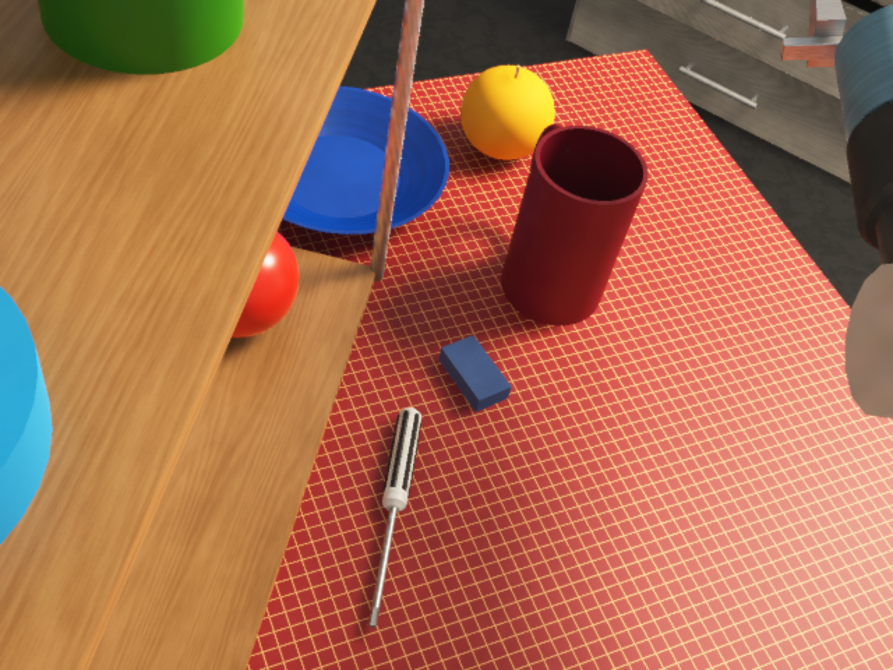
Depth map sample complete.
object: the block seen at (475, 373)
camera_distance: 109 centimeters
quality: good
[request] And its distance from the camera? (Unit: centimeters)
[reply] 109 centimetres.
